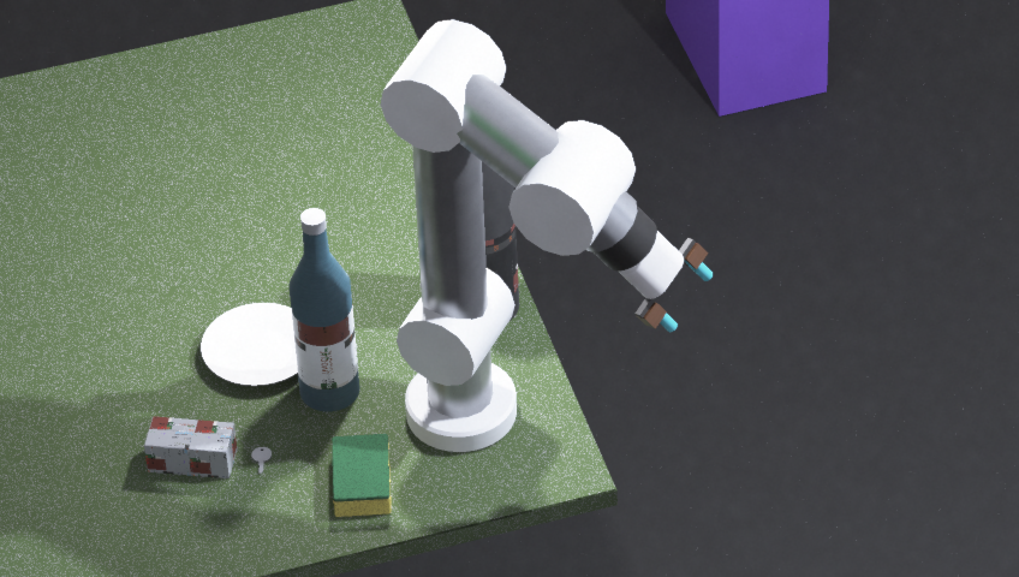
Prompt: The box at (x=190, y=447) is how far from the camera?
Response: 4.79 m

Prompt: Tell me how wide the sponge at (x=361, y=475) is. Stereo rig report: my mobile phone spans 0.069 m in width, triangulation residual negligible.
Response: 0.07 m

